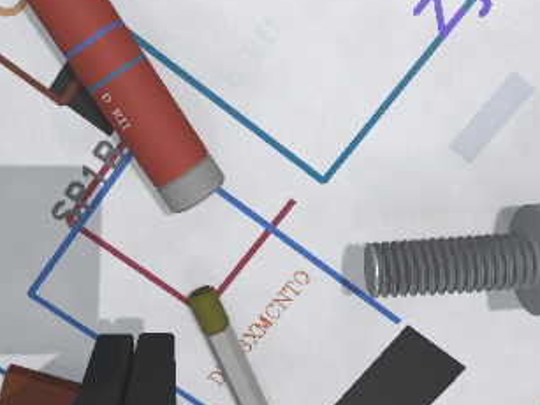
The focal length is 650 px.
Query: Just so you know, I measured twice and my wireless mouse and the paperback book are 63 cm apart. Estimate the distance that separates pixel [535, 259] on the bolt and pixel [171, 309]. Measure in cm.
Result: 10.3
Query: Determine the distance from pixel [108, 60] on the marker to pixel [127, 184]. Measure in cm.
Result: 3.9
